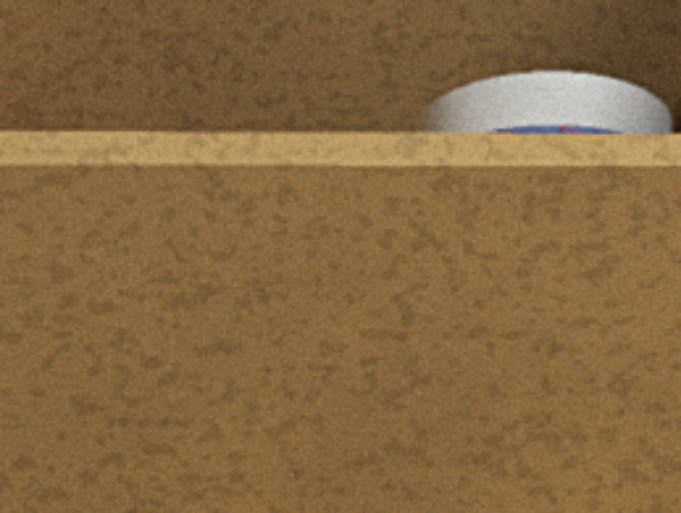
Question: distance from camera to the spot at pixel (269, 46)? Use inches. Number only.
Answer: 35.8

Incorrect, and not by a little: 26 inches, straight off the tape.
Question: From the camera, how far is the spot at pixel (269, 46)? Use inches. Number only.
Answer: 26

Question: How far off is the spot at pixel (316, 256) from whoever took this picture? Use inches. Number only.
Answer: 20

